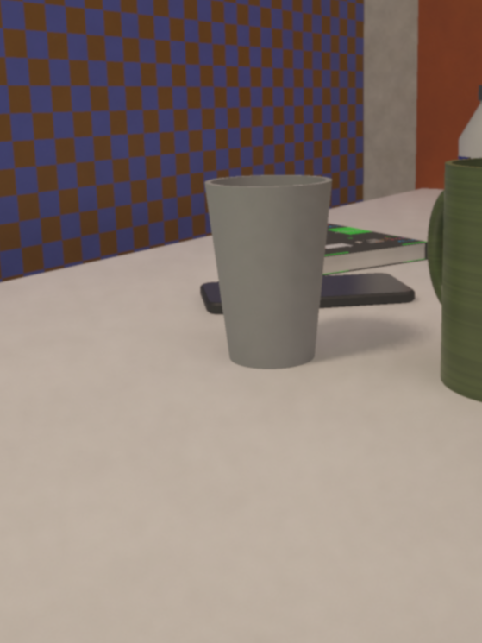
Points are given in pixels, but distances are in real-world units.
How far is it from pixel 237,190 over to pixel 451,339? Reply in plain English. Close to 127 mm.
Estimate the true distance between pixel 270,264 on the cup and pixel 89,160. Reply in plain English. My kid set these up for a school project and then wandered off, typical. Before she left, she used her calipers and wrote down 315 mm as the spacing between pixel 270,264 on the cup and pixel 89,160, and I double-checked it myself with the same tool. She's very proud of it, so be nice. Using the given value, 315 mm.
